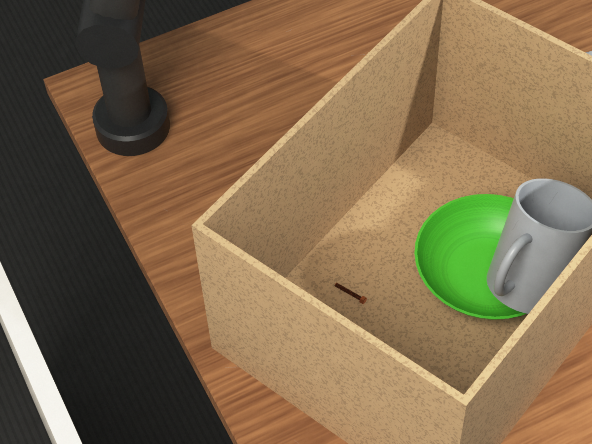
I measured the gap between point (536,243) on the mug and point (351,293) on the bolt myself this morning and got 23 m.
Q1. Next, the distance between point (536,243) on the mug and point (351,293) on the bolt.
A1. Roughly 22.6 centimeters. The 23 m figure must have the wrong number or unit.

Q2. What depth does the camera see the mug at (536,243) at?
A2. 120.3 centimeters

